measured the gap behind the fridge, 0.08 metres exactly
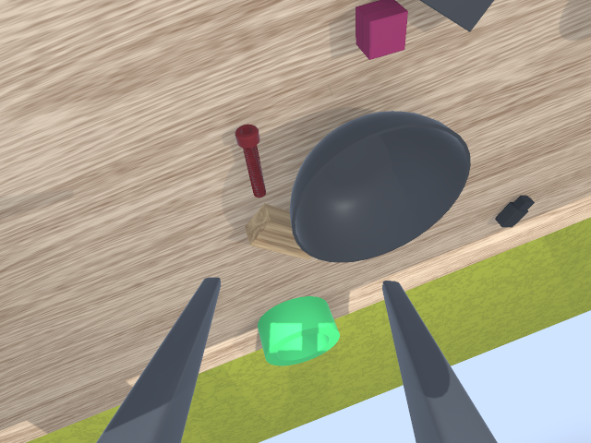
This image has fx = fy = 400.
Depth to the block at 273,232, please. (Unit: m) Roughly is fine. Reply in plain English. Along the camera's viewing axis, the block at 273,232 is 0.39 metres out.
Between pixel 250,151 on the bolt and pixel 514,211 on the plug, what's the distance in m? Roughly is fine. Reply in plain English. The direct distance between pixel 250,151 on the bolt and pixel 514,211 on the plug works out to 0.38 metres.
